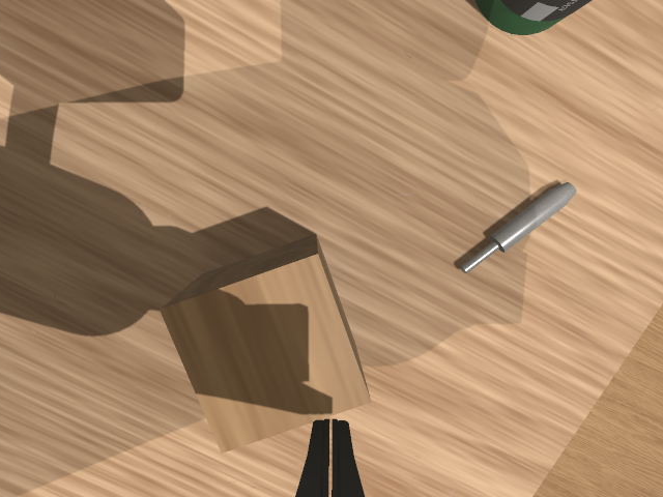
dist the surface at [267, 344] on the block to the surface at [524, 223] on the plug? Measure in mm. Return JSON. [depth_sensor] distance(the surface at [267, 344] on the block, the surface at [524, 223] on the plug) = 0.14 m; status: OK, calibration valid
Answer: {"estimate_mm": 140}
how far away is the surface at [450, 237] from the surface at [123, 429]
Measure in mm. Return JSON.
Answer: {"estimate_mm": 206}
